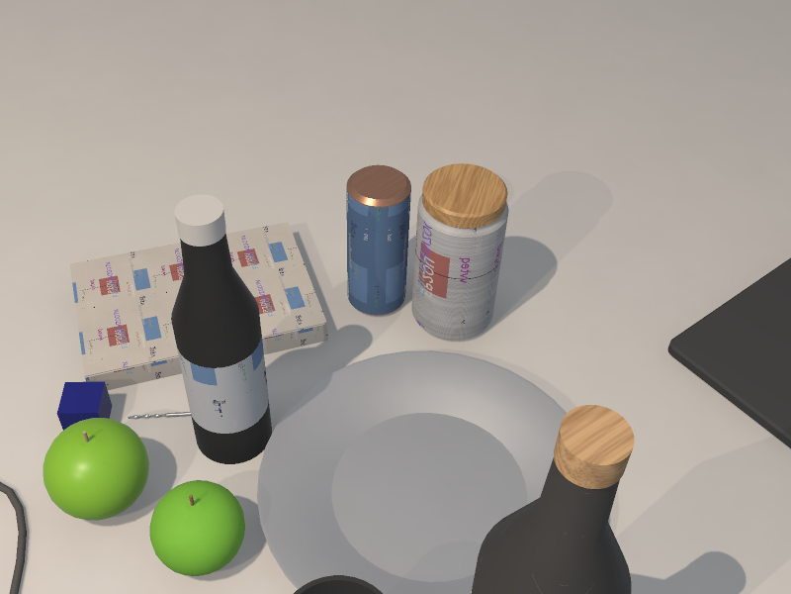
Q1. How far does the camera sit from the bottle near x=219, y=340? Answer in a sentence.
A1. I'd estimate 24.2 in.

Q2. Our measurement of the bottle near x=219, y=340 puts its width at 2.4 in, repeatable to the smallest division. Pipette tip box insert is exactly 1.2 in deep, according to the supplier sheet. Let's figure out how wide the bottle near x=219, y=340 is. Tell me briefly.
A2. According to the information above, 2.4 in.

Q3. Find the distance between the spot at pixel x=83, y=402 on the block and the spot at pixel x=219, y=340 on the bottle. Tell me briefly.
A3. 6.9 in

